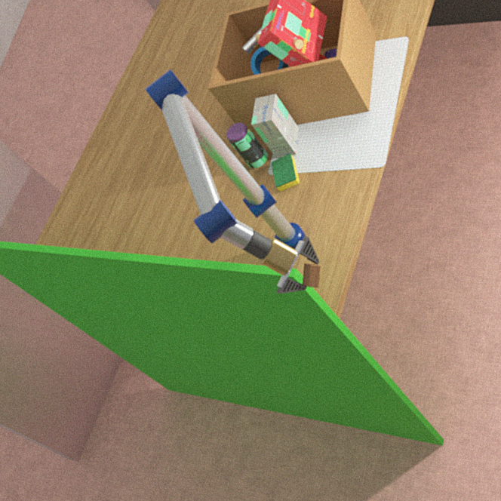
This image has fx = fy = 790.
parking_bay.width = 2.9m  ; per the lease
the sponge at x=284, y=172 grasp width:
0.07m
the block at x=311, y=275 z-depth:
1.56m
